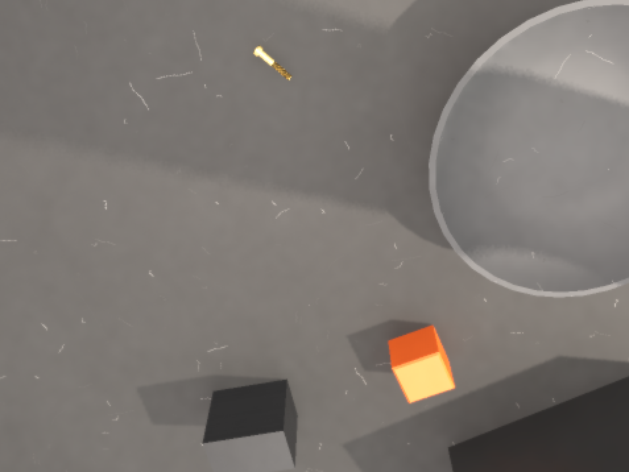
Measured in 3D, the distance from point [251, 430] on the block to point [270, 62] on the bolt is 193 millimetres.
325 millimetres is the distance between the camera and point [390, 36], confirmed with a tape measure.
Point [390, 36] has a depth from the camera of 325 millimetres.
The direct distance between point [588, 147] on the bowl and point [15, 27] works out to 269 millimetres.
